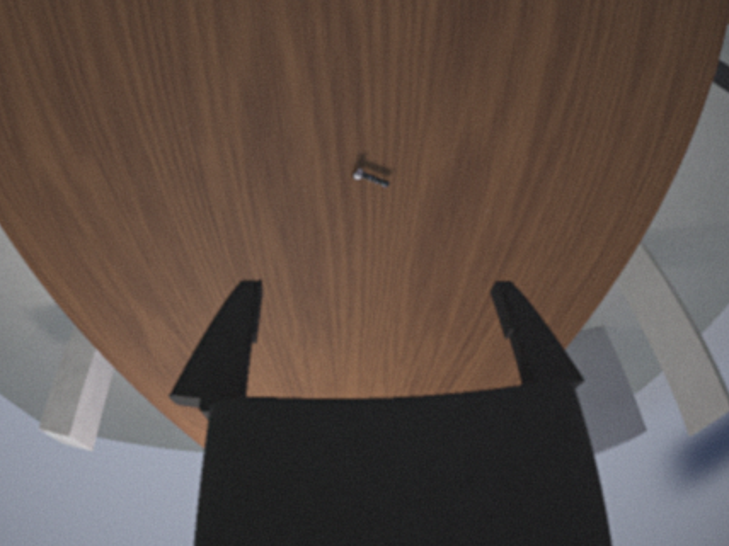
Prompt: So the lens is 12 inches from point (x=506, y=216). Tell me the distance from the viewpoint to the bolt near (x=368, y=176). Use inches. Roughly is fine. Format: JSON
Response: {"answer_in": 10}

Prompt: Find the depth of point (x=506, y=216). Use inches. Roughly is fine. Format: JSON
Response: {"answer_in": 12}

